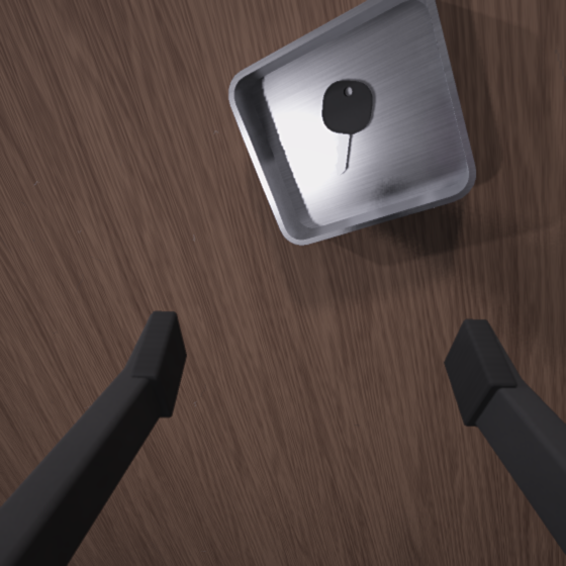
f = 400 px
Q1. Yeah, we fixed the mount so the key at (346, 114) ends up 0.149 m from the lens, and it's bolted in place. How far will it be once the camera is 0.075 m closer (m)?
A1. 0.074

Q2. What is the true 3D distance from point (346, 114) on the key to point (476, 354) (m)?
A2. 0.101

